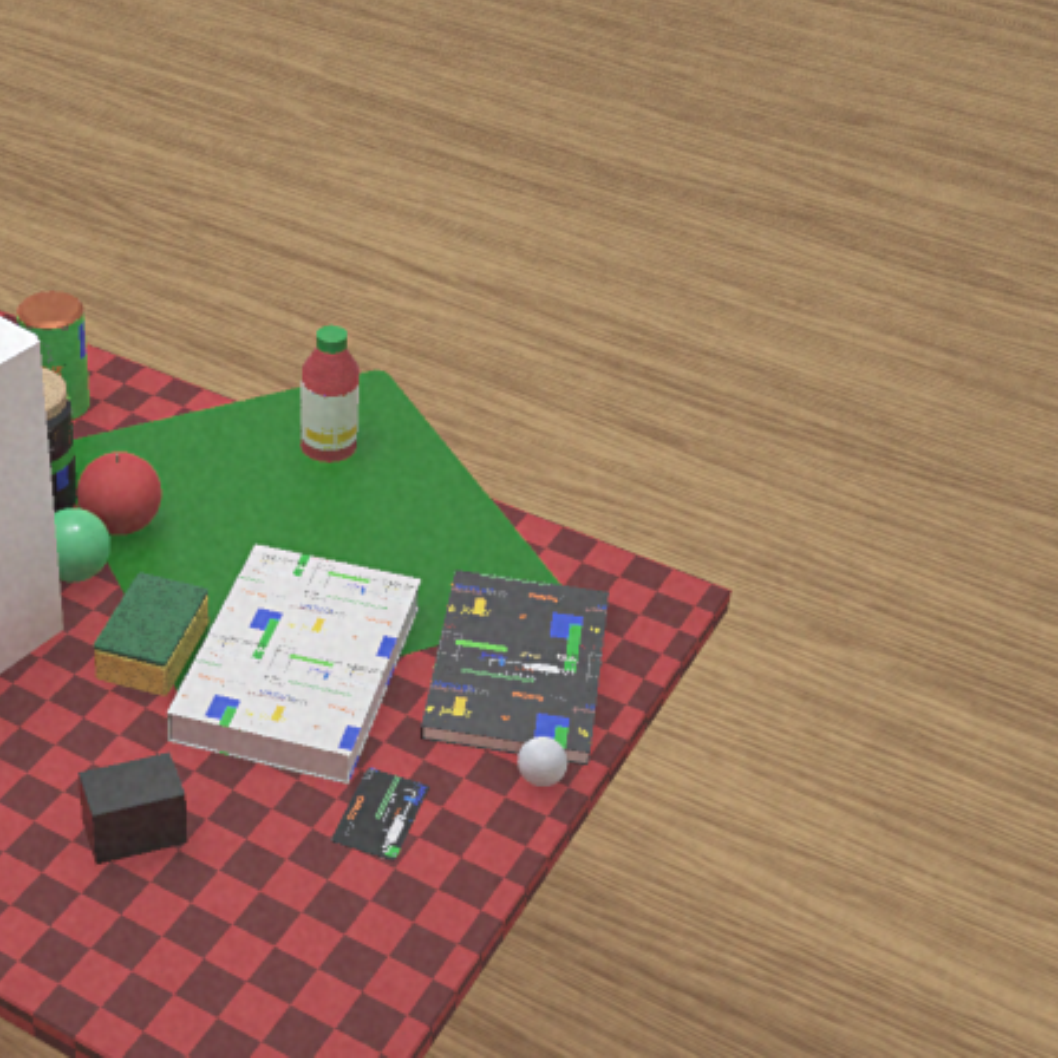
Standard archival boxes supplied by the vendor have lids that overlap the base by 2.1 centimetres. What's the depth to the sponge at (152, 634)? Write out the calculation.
Real span ≈ 7.4 cm
Edges: (114, 612), (188, 654)
Span in pixels = sqrt((188 - 114)^2 + (654 - 612)^2) = 85 px
Focal length ≈ 1880 px
Depth = focal length * real span / span in pixels = 1880 * 7.4 / 85 = 163.7 cm
